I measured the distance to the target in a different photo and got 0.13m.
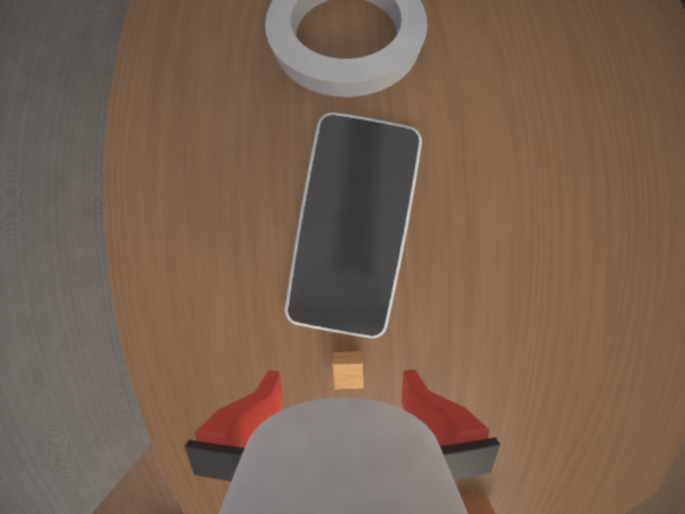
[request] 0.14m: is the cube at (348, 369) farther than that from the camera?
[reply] yes
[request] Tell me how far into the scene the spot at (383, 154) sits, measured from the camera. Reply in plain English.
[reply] That's 0.2m.
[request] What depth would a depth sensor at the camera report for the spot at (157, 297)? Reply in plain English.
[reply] That's 0.22m.
